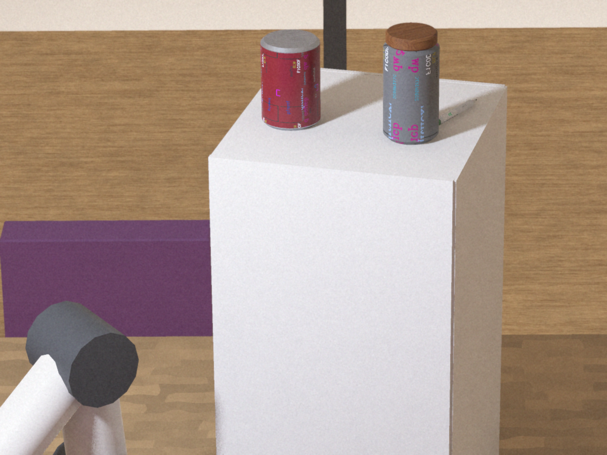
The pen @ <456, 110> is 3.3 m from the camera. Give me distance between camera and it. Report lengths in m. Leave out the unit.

3.3

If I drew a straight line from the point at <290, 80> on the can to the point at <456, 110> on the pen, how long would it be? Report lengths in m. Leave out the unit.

0.21

